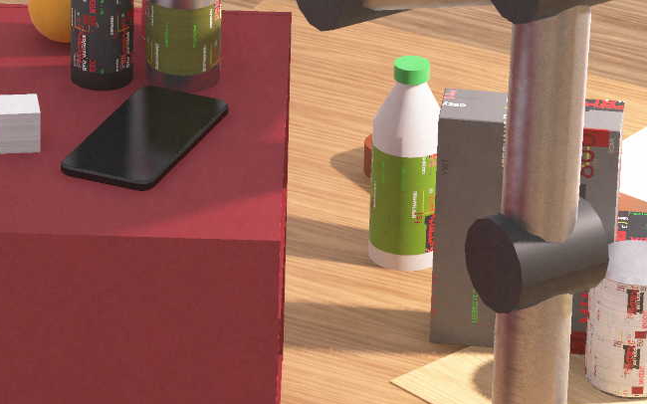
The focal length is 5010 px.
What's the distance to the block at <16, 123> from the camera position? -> The depth is 3.7 m.
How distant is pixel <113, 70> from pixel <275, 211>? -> roughly 0.23 m
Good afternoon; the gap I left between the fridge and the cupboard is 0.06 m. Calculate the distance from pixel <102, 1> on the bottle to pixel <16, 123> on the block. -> Around 0.13 m, point to point.
